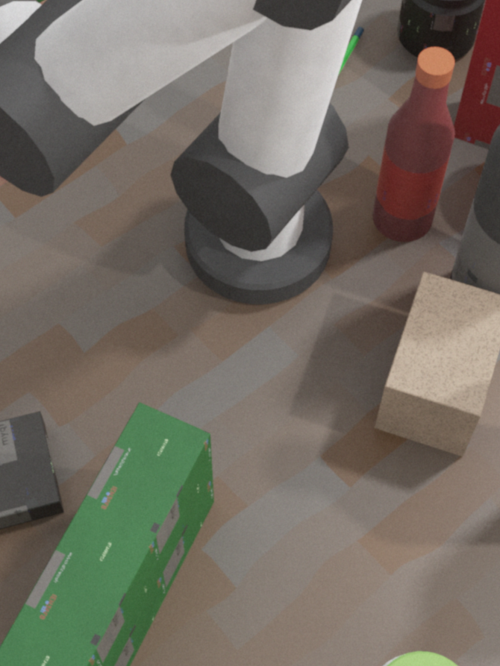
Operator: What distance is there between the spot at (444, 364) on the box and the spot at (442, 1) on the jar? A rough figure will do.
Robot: 0.41 metres
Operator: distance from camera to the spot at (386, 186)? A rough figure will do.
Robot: 1.1 metres
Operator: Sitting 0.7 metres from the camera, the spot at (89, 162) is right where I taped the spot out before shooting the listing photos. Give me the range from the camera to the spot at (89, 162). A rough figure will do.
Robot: 0.7 metres
